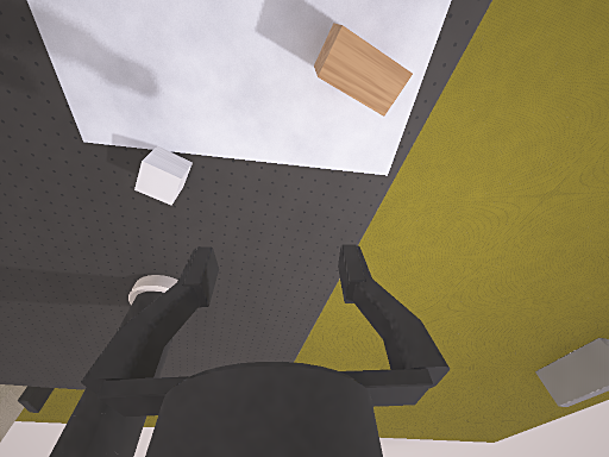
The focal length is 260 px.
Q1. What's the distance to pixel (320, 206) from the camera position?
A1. Roughly 327 millimetres.

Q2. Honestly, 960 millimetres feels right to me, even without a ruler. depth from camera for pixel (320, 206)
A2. I'd say 327 millimetres.

